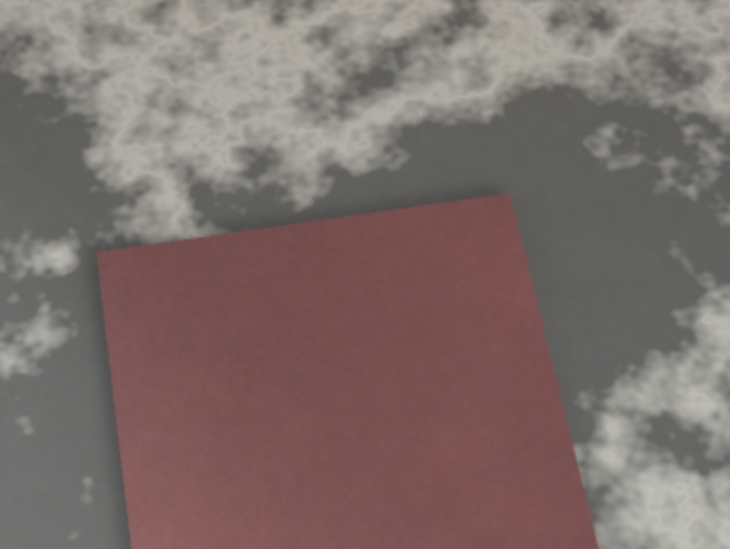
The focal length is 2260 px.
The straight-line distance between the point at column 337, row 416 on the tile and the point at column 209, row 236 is 0.04 m.
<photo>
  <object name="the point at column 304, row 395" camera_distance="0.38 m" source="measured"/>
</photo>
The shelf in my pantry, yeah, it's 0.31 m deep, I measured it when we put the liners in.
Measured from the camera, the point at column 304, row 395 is 0.38 m away.
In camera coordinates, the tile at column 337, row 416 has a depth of 0.38 m.
